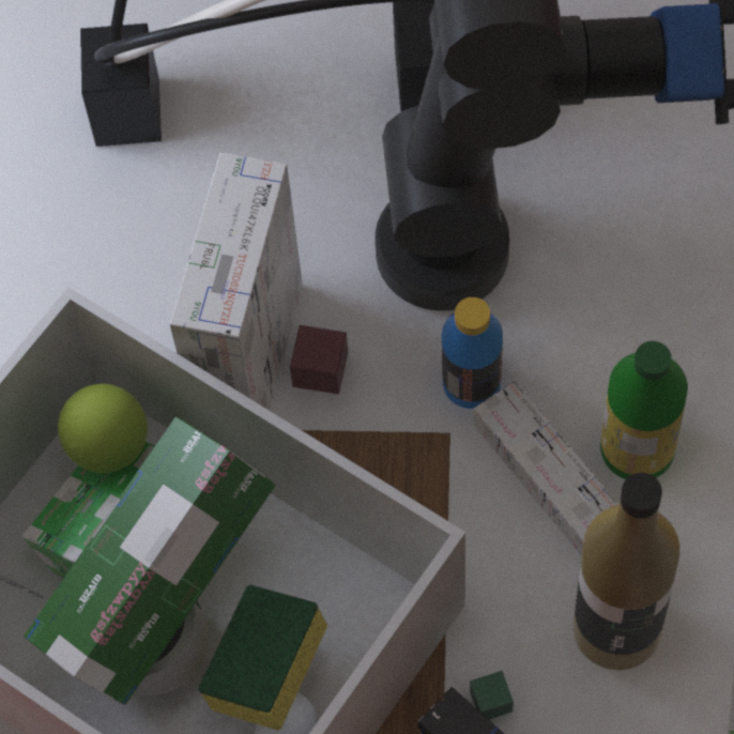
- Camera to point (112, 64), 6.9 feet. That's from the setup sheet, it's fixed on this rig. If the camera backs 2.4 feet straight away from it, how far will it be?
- 9.3 feet
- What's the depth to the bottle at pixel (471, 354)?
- Approximately 6.4 feet
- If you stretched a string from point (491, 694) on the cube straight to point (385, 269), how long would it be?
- Approximately 1.3 feet
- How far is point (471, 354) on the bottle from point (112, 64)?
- Approximately 1.4 feet
